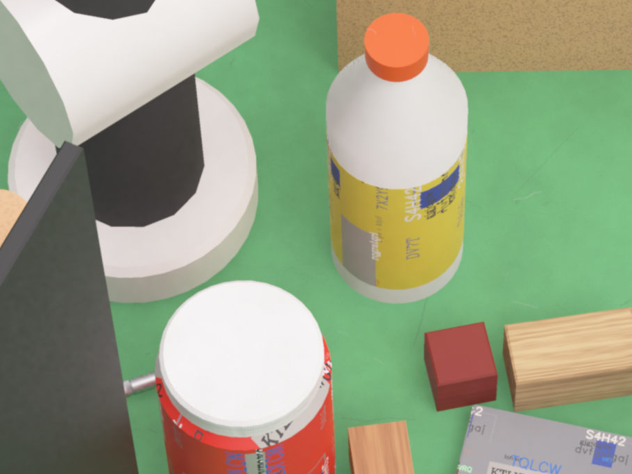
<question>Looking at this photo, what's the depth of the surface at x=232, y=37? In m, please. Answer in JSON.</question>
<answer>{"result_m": 1.48}</answer>
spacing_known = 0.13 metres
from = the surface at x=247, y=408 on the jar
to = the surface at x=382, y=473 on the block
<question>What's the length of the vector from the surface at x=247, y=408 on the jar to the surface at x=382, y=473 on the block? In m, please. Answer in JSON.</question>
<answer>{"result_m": 0.13}</answer>
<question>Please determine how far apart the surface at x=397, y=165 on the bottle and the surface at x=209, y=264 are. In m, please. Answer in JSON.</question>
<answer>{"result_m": 0.16}</answer>
